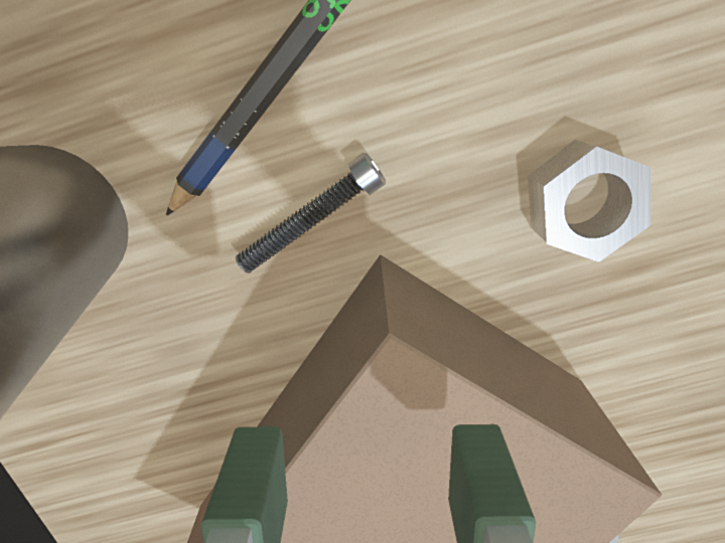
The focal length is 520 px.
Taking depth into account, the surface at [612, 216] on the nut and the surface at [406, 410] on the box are 9.5 centimeters apart.
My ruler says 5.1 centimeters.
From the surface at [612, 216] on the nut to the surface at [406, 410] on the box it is 5.1 centimeters.
